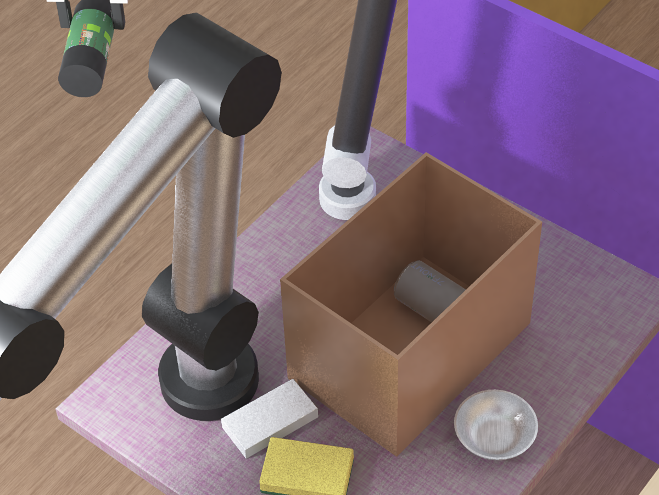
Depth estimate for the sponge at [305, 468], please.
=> 2.04 m
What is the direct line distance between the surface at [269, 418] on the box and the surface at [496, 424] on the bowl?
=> 0.31 m
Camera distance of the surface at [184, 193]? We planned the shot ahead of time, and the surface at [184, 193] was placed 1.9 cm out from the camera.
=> 1.9 cm can't be right. It looks like about 1.88 m.
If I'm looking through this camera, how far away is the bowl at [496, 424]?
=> 2.11 m
